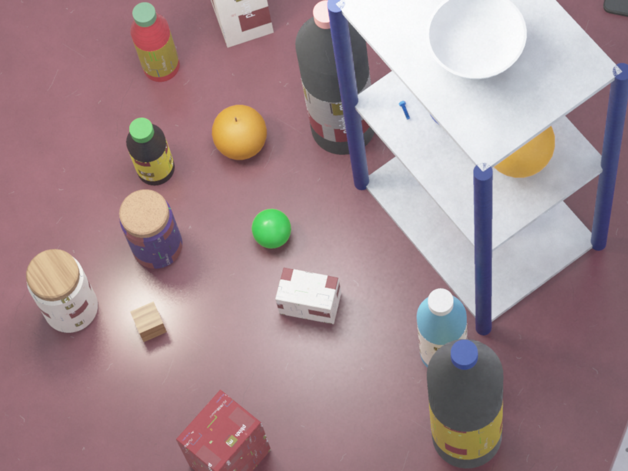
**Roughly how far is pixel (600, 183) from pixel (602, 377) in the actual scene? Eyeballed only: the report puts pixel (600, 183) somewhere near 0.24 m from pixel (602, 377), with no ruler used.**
0.27 m

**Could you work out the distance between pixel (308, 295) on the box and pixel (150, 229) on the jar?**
0.22 m

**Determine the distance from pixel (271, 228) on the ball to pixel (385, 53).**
0.46 m

